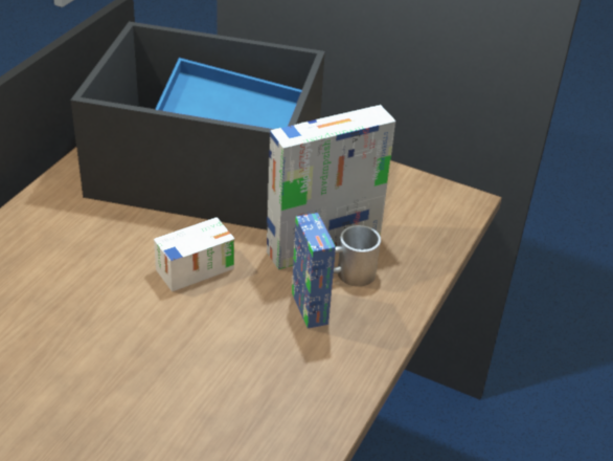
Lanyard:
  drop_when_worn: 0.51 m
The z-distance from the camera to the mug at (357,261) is 1.7 m.
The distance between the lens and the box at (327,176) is 1.68 m.
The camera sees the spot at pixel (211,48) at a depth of 1.96 m.
